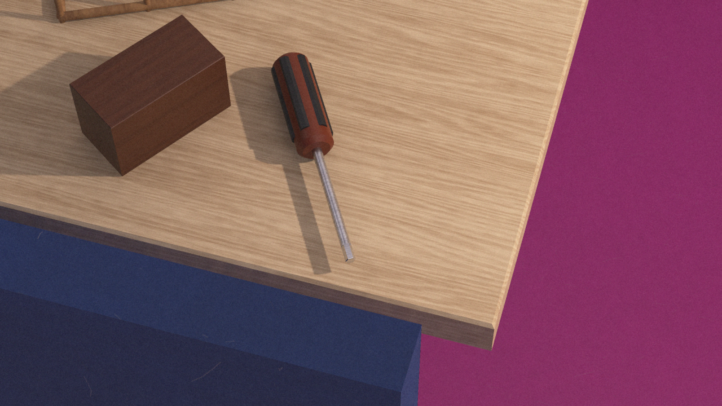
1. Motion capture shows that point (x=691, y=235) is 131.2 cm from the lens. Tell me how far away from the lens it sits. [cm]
131.2 cm.
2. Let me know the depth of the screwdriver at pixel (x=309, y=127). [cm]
66.8 cm.
